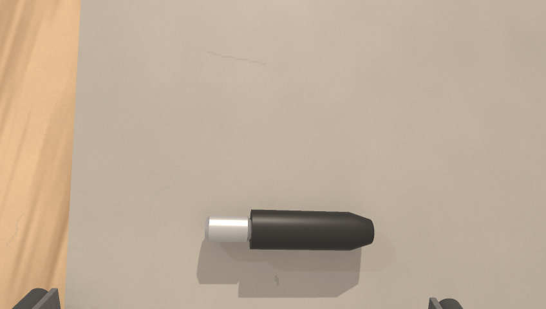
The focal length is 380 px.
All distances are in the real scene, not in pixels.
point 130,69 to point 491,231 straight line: 13.7 cm
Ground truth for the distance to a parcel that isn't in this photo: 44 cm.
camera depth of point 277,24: 13.5 cm
